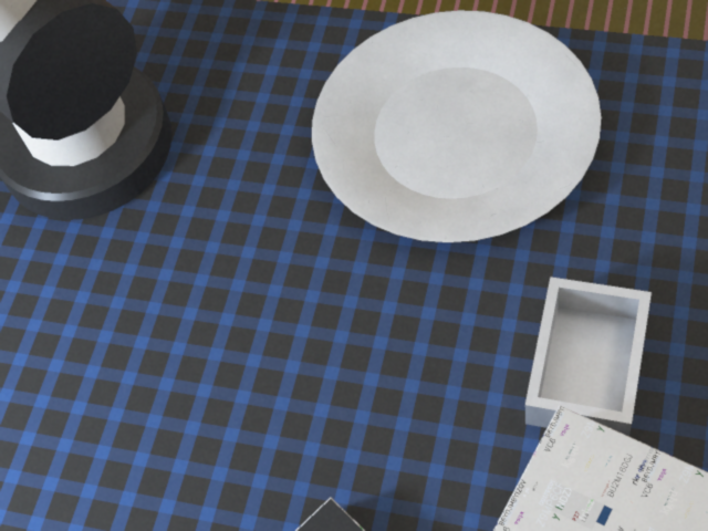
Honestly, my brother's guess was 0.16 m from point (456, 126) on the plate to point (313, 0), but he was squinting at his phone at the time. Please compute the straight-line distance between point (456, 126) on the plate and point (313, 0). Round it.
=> approx. 1.22 m
